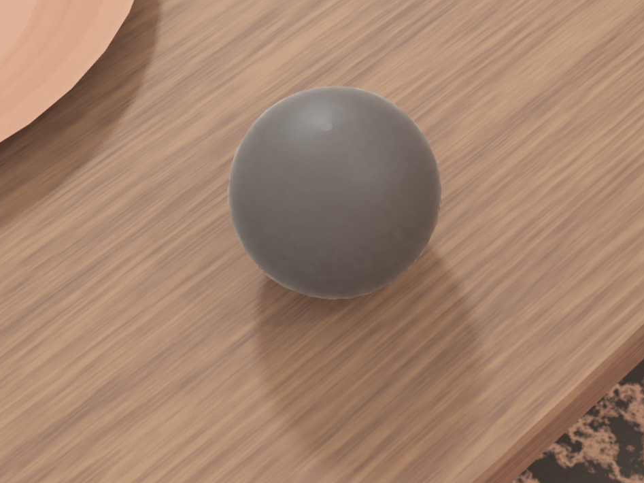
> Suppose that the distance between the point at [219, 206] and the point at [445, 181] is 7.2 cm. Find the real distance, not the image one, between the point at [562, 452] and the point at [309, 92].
63.5 cm
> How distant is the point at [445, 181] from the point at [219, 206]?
7.2 cm
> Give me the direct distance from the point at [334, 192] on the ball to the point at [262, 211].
2.1 cm
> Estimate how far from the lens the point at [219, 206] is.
34.7 cm
